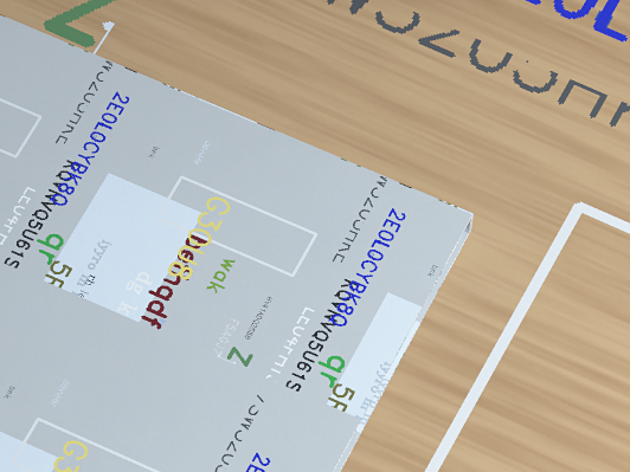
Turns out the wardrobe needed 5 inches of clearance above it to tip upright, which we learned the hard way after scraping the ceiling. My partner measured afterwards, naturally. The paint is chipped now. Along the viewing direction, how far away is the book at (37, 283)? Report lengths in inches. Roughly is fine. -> 44 inches
